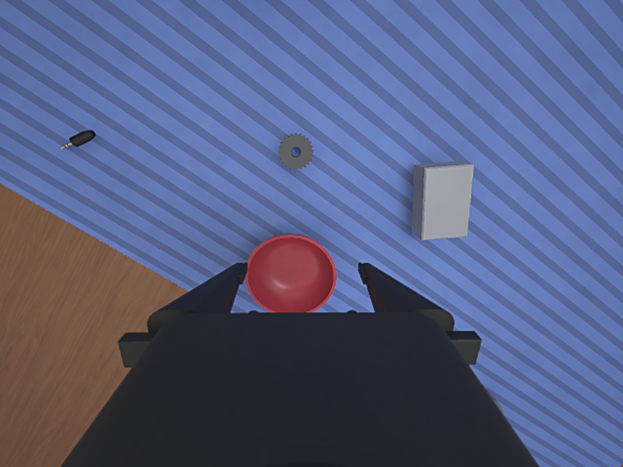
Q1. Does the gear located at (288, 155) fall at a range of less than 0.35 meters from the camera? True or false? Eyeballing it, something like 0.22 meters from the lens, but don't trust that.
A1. true

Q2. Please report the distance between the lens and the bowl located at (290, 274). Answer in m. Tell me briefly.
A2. Somewhere near 0.32 meters.

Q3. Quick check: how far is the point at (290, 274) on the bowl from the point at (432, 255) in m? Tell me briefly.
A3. Roughly 0.16 meters in a straight line.

